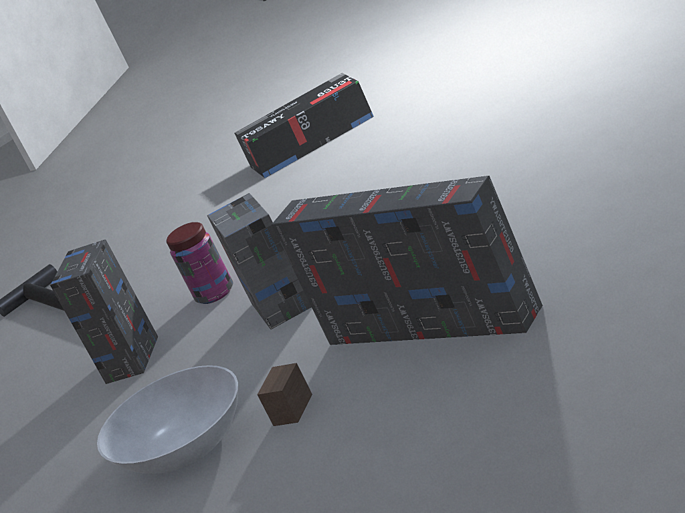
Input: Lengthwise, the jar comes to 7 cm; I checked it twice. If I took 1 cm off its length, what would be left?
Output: That comes to 6 cm.
